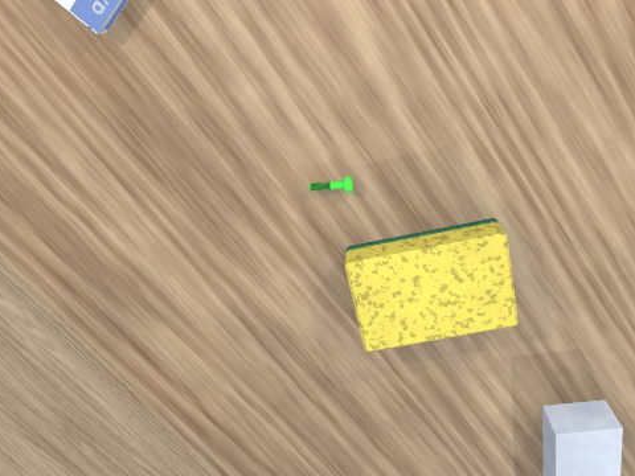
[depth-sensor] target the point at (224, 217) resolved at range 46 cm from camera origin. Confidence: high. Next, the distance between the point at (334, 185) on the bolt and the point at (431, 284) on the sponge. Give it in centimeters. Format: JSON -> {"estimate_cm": 10}
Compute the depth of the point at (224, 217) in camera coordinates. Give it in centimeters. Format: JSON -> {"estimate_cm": 46}
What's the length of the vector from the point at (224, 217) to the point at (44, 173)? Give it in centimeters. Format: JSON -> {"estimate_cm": 13.4}
